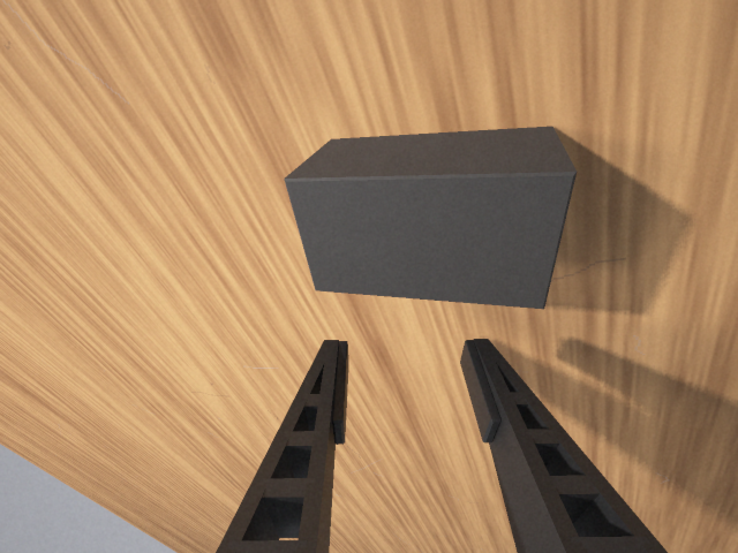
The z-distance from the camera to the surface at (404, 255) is 7 cm.
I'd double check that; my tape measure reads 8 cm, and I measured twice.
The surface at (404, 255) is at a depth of 8 cm.
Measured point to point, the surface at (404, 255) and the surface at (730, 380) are 12 cm apart.
